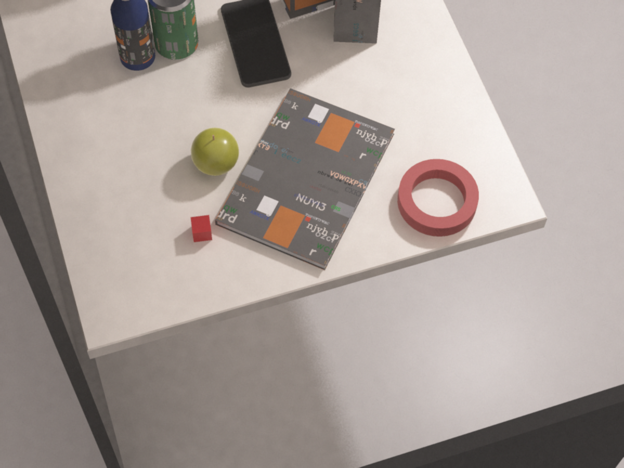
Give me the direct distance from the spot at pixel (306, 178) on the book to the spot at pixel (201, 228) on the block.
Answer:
It comes to 0.17 meters.
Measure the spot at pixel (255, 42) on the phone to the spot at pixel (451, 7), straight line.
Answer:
Looks like 0.93 meters.
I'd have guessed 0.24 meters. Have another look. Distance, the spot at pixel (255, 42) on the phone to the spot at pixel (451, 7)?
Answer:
About 0.93 meters apart.
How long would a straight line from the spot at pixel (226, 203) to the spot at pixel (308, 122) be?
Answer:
Looks like 0.18 meters.
